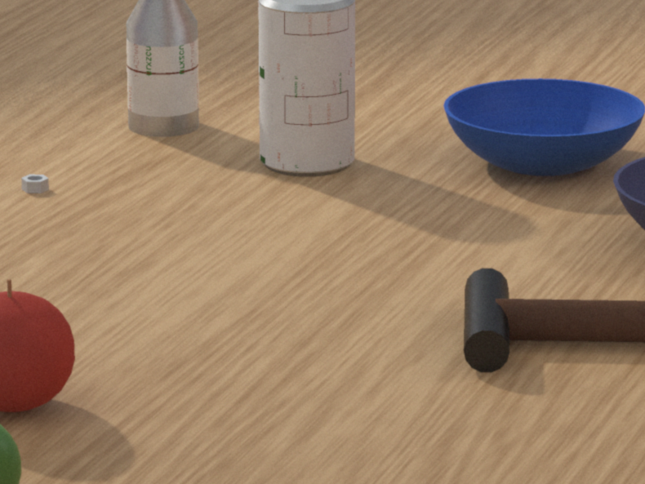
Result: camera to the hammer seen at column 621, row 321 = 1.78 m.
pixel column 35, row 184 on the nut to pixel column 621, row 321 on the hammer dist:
0.42 m.
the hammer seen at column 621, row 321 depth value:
1.78 m.
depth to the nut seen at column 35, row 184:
2.03 m.
